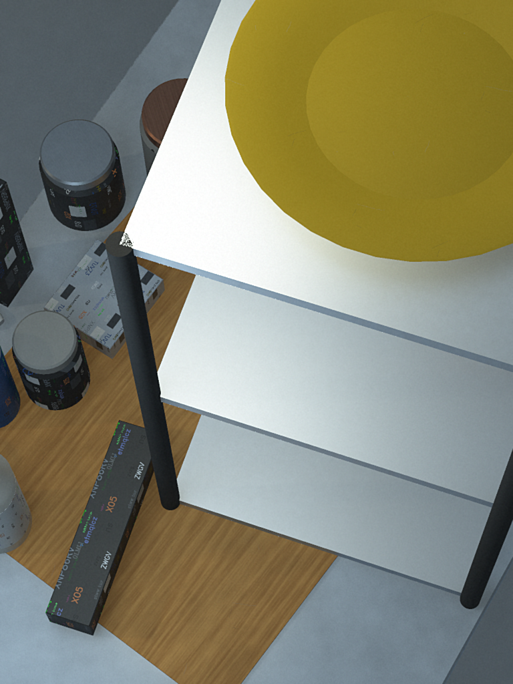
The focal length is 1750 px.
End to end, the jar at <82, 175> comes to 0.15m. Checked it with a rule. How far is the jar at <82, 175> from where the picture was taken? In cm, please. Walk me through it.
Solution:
True size = 15.0 cm (as stated)
Endpoints: (68, 120), (97, 228)
Apparent size = √((97 − 68)² + (228 − 120)²) = 112 px
Distance from the camera = focal length × true size ÷ apparent size = 1750 × 15.0 ÷ 112 = 234.4 cm
